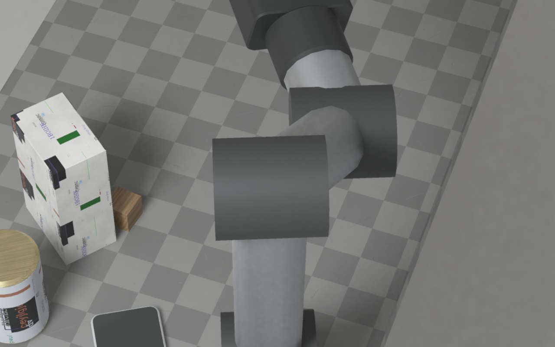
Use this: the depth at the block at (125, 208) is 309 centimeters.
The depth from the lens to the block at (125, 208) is 309 centimeters.
